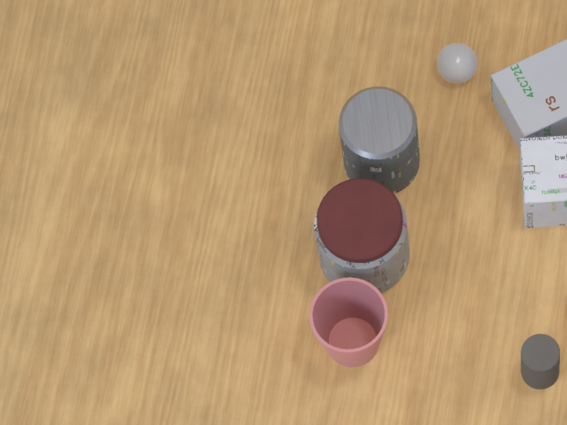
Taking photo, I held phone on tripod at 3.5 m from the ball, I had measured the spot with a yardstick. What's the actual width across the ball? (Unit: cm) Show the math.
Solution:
Distance ≈ 350.0 cm (given)
Endpoints: (437, 63), (476, 63)
Size in the image = 476 - 437 = 39 px
Focal length ≈ 3410 px
Physical size = distance · size in the image / focal length = 350.0 · 39 / 3410 = 4.0 cm
